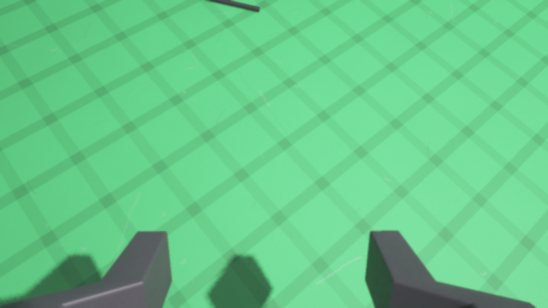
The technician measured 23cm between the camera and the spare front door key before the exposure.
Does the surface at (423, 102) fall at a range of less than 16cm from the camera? Nope
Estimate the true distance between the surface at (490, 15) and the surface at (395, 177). 15.8cm
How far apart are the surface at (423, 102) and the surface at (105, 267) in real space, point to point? 19.9cm
